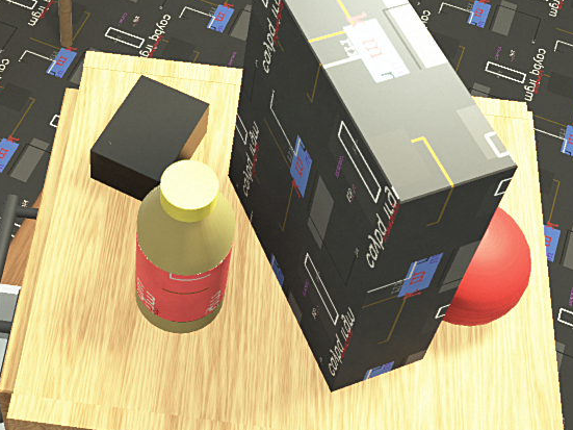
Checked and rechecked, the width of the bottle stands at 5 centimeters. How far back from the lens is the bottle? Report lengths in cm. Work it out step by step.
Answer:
Physical size = 5.0 cm, as given
Edge pixels: (136, 245), (231, 248)
Size in pixels = √((231 - 136)² + (248 - 245)²) = 95 px
Focal length ≈ 1140 px
Depth = focal length × physical size / size in pixels = 1140 × 5.0 / 95 = 60.0 cm
